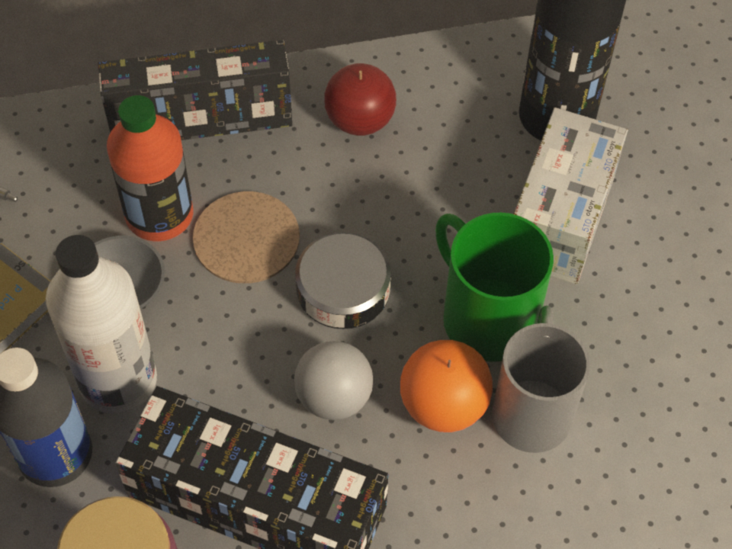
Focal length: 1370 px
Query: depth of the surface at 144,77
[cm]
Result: 125.8 cm
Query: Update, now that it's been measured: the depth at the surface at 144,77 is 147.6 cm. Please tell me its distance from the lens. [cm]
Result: 147.6 cm
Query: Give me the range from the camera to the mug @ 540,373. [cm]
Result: 138.3 cm
